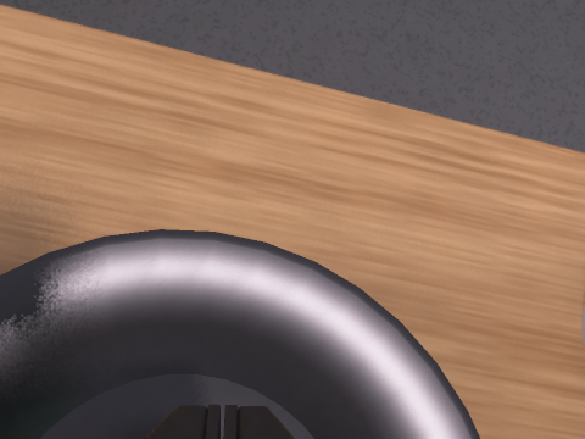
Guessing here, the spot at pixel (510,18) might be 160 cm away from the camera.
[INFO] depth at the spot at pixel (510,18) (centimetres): 137.7
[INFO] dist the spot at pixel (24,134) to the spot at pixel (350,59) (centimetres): 107.8
